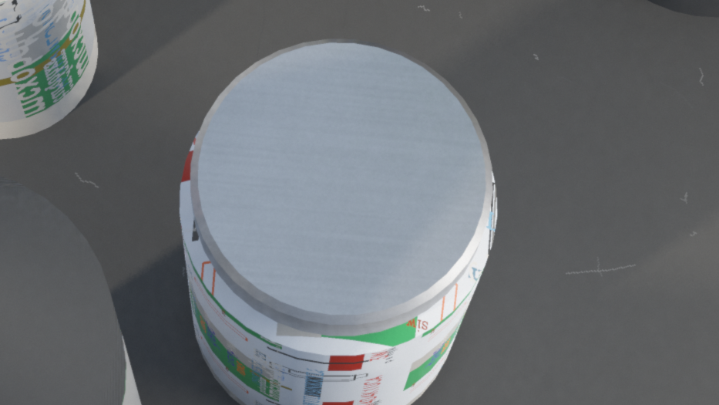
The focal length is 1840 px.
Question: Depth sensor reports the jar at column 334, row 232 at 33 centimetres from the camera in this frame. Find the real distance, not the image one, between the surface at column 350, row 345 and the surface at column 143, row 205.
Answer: 10.4 centimetres

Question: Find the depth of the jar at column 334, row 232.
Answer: 33 centimetres

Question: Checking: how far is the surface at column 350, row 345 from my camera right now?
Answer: 33.7 centimetres

